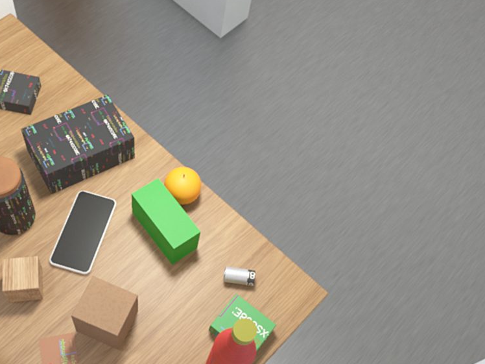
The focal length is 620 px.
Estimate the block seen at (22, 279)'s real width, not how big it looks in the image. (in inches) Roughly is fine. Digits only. 2
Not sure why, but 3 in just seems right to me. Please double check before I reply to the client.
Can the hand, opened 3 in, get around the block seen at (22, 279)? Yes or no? Yes
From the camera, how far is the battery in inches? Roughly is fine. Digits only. 40
